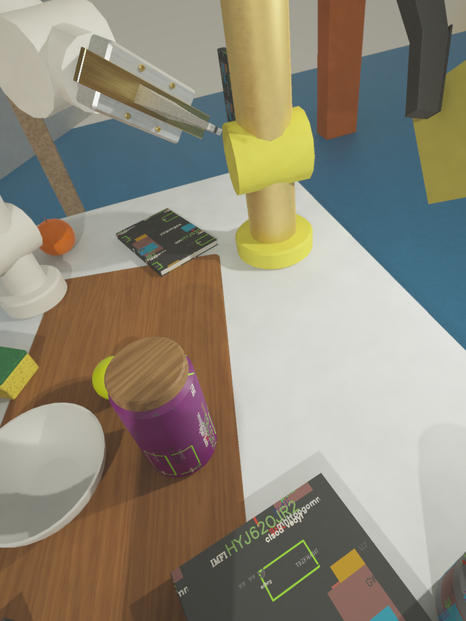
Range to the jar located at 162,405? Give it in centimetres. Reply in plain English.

The z-distance from the camera to the jar located at 162,405 is 33.1 centimetres.

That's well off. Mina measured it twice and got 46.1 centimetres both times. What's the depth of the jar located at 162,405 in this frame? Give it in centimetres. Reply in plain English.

In camera coordinates, the jar located at 162,405 has a depth of 46.1 centimetres.

